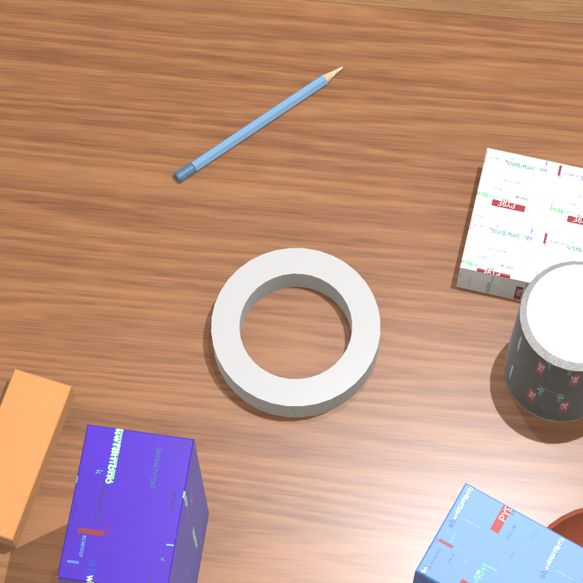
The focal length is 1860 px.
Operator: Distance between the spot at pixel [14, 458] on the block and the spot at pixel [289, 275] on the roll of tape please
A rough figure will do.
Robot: roughly 22 centimeters
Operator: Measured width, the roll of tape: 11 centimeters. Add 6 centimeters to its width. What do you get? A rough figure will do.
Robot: 17 centimeters
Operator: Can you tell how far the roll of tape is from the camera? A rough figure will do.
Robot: roughly 123 centimeters
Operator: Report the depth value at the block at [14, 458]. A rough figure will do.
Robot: roughly 119 centimeters
